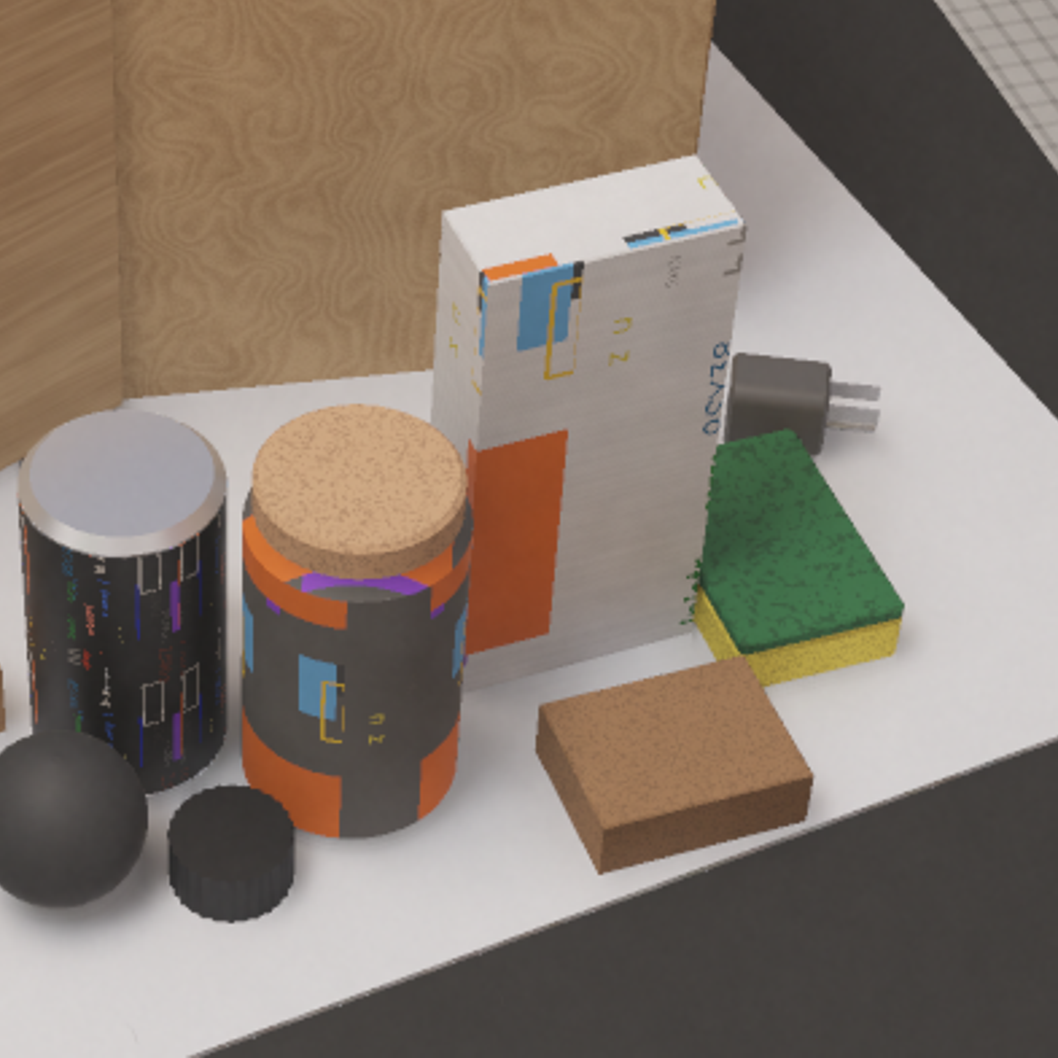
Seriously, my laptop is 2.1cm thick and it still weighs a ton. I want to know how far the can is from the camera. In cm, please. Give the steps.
Actual span ~ 11.3 cm
Opposite edges: (121, 410), (121, 752)
Span in the image = 752 - 410 = 342 px
Focal length ~ 3310 px
Depth = focal length * actual span / span in the image = 3310 * 11.3 / 342 = 109.4 cm
